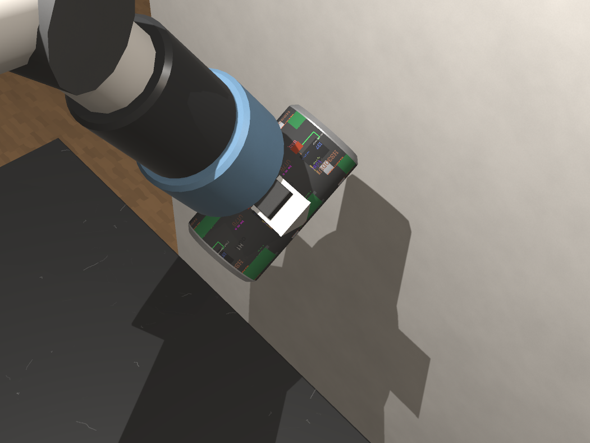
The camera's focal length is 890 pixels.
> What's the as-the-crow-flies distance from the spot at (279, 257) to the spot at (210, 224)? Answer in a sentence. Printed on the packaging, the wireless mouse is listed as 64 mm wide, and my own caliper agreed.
A straight line from the spot at (279, 257) to the spot at (210, 224) would be 376 mm long.
